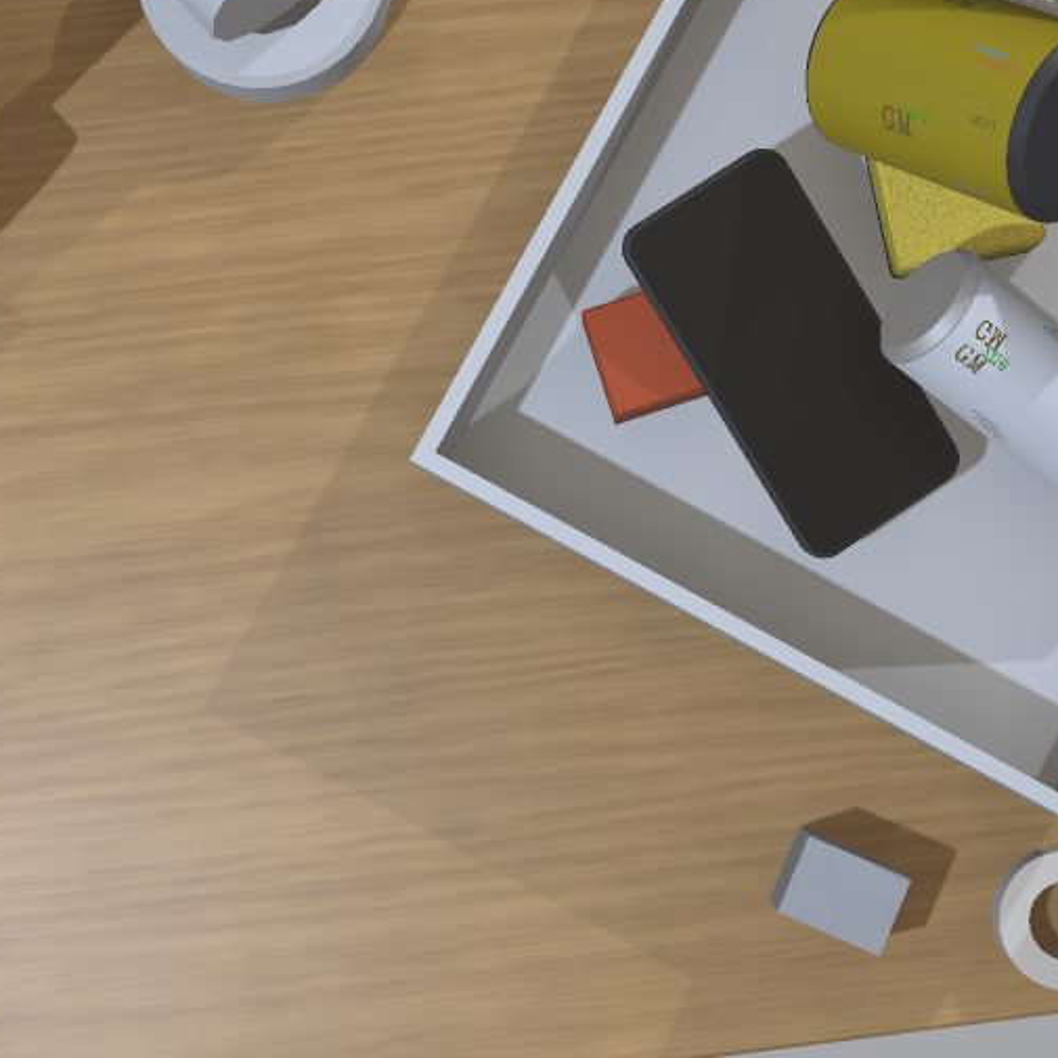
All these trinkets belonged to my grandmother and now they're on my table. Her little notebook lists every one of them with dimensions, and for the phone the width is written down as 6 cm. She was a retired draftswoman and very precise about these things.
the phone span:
12 cm
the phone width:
6 cm
